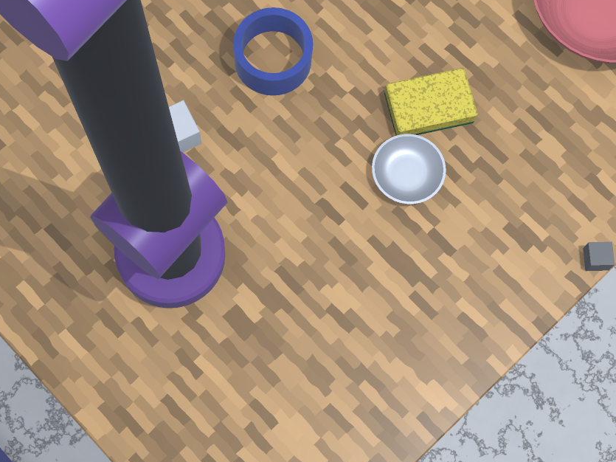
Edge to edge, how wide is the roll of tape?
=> 0.3 feet
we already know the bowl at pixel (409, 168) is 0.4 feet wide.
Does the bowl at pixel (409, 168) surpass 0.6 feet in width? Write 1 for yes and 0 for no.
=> 0
